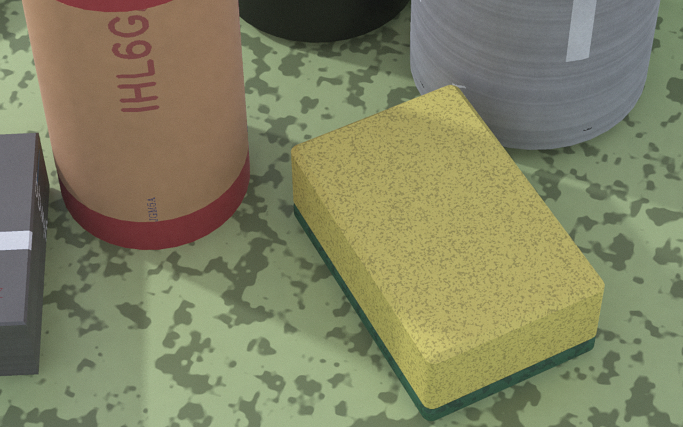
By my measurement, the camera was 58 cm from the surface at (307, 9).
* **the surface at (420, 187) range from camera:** 51.9 cm.
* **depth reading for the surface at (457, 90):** 54.2 cm.
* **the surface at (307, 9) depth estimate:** 58 cm.
